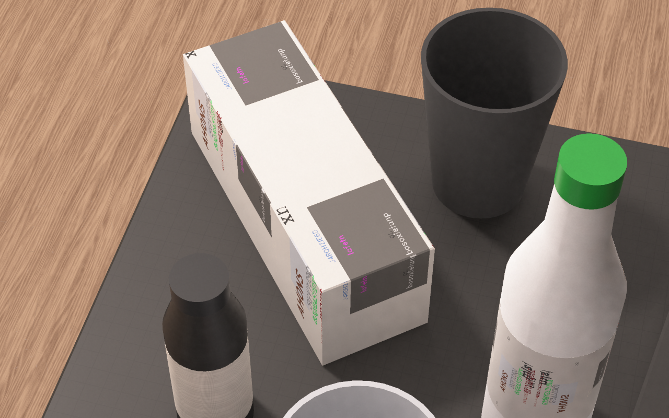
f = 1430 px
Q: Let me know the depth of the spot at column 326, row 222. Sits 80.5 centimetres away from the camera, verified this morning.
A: 80.5 centimetres
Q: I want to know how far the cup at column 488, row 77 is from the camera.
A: approx. 89.3 centimetres
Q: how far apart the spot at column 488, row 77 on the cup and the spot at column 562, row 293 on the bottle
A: approx. 25.1 centimetres
